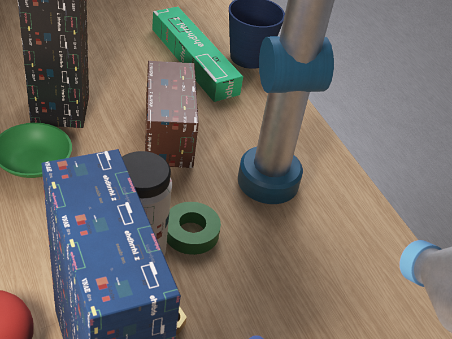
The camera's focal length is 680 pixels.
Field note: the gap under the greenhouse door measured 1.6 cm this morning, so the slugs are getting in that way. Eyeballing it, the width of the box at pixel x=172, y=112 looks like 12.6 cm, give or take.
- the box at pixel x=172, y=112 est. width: 6.5 cm
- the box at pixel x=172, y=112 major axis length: 14.6 cm
